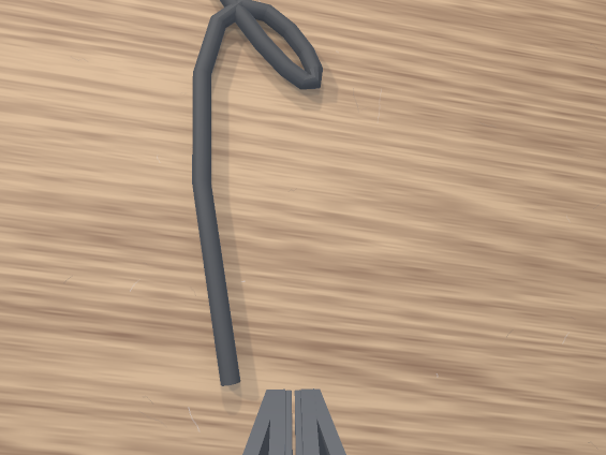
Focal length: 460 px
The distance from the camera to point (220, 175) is 16.1 centimeters.
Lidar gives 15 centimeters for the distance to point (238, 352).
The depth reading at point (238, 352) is 15 centimeters.
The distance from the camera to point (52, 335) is 14.4 centimeters.
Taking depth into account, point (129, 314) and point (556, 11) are 20 centimeters apart.
